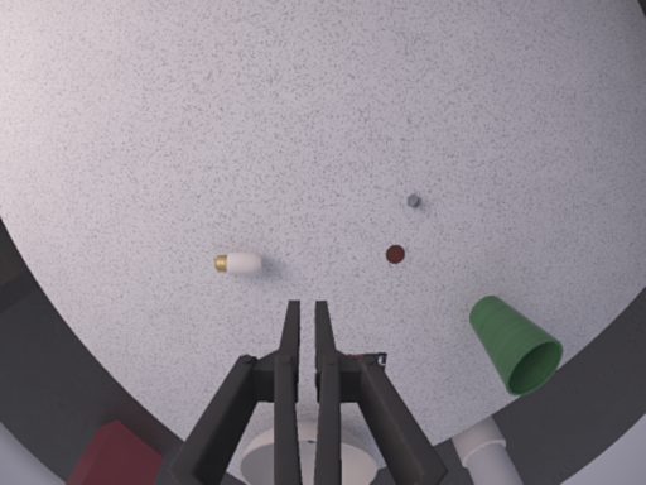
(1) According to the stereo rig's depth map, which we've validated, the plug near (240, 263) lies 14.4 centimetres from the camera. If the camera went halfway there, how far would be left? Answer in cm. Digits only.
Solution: 7.2
